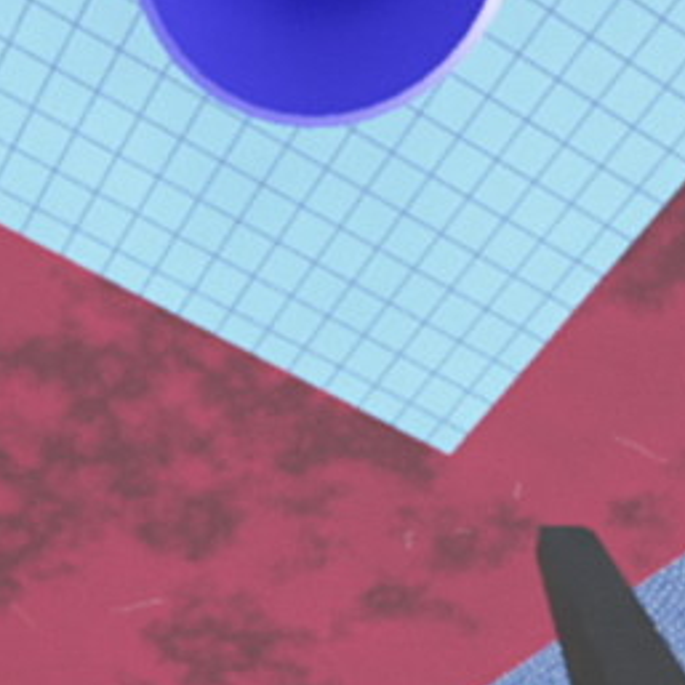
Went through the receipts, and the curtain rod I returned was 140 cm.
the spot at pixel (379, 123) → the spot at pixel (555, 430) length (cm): 14.5
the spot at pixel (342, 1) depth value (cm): 34
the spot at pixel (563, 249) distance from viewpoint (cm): 41
